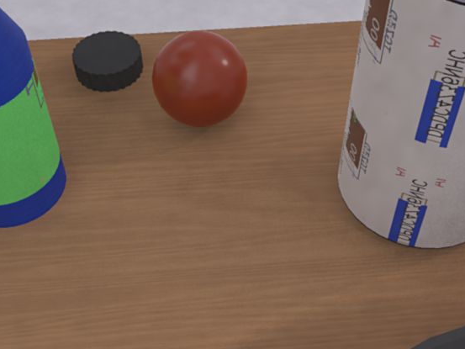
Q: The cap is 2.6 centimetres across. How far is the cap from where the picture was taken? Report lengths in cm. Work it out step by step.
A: Actual size = 2.6 cm (as stated)
Edges: (74, 66), (141, 56)
Size in the image = √((141 − 74)² + (66 − 56)²) = 68 px
Focal length ≈ 690 px
Distance = focal length × actual size / size in the image = 690 × 2.6 / 68 = 26.4 cm
